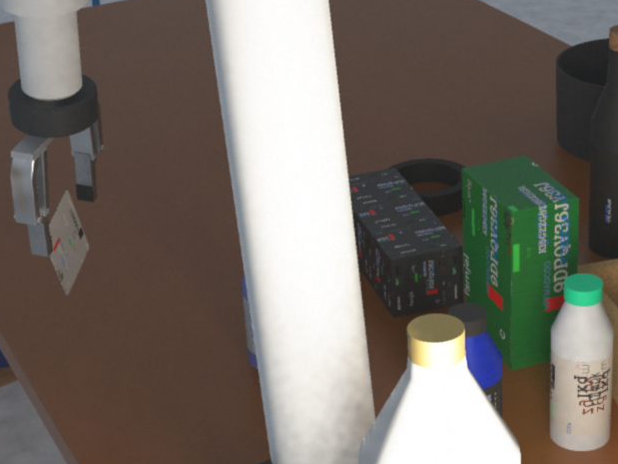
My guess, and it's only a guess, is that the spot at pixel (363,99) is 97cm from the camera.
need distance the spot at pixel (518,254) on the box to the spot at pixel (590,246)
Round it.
26cm
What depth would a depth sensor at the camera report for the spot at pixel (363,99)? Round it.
189cm
